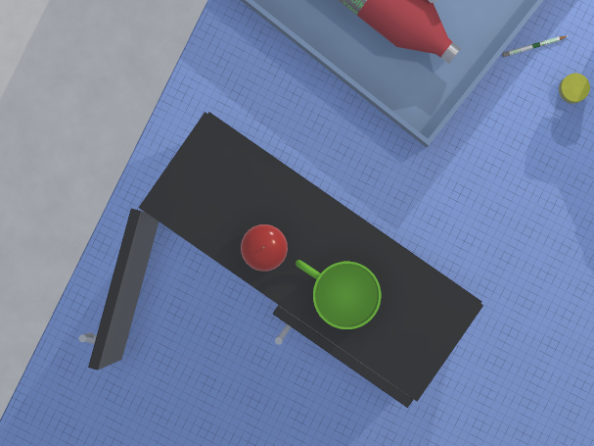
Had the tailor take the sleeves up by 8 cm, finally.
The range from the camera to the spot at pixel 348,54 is 395 cm.
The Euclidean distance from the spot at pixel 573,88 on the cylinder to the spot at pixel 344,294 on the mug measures 62 cm.
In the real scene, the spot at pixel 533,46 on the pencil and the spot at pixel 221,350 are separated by 67 cm, point to point.
